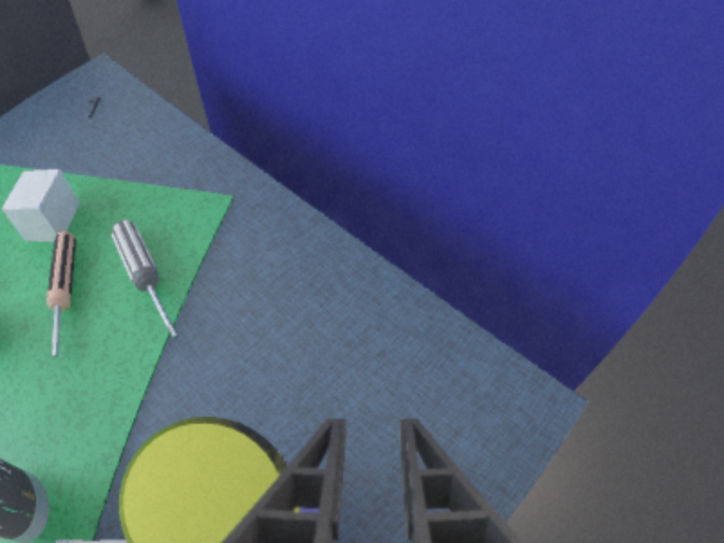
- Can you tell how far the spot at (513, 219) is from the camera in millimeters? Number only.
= 426
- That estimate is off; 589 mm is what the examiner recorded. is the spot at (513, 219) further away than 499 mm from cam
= yes
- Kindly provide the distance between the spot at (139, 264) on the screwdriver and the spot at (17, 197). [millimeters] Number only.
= 195
